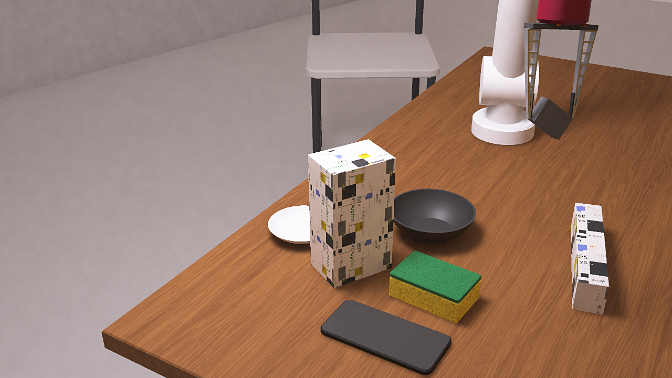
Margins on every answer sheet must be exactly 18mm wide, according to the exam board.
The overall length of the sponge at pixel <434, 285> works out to 111mm.
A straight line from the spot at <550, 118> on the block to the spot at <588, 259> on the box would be 219mm long.
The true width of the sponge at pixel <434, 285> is 72mm.
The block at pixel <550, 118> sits 822mm from the camera.
